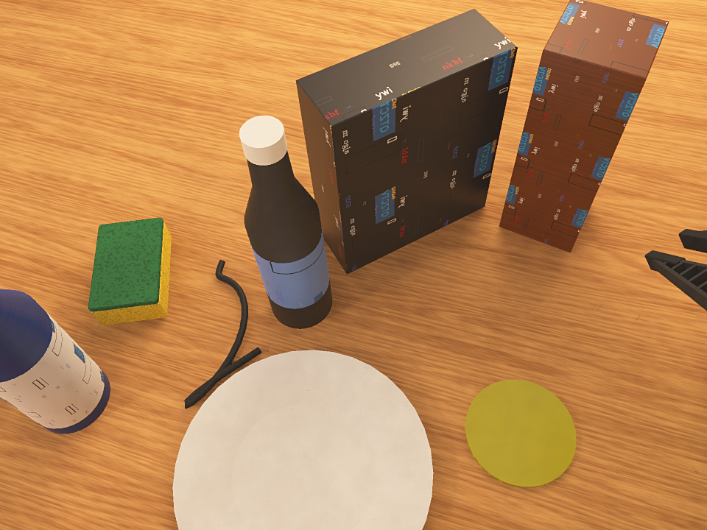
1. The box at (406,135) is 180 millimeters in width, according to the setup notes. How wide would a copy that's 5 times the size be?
900 millimeters
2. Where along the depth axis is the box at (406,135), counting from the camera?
495 millimeters
